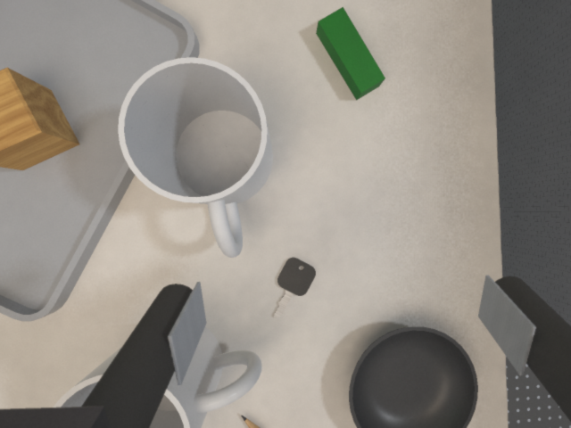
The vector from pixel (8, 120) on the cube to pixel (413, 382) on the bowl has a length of 34.9cm.
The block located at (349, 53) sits 26.9cm from the camera.
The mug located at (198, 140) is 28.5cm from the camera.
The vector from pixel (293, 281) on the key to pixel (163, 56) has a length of 20.5cm.
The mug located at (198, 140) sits 28.5cm from the camera.
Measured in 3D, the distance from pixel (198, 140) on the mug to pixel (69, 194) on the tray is 10.6cm.
